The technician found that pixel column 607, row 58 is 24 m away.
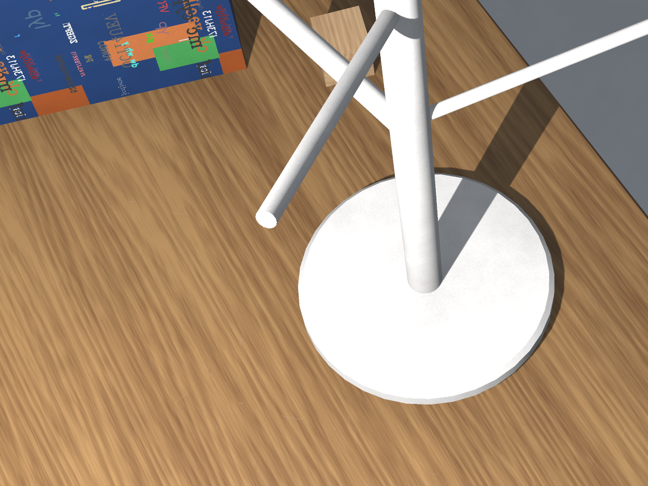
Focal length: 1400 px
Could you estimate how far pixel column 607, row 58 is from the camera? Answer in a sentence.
About 1.92 m, going by the photo. Is 24 m a typo?

